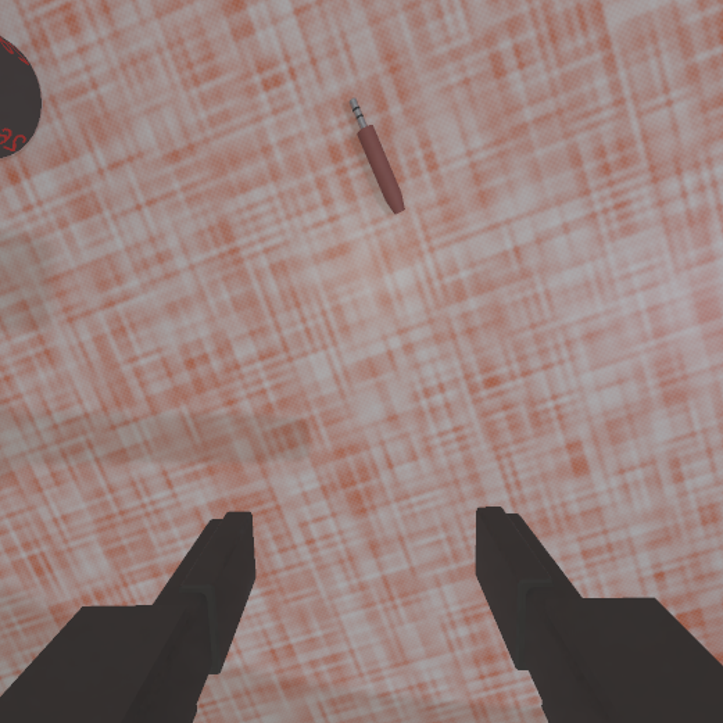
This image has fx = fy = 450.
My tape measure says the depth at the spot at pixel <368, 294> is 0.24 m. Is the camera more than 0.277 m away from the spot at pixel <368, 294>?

Nope

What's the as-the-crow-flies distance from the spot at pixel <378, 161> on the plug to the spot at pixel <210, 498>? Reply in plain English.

Going straight from the spot at pixel <378, 161> on the plug to the spot at pixel <210, 498> covers 0.206 m.

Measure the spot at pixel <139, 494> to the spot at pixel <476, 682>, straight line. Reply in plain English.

Between the spot at pixel <139, 494> and the spot at pixel <476, 682>, the distance is 0.234 m.

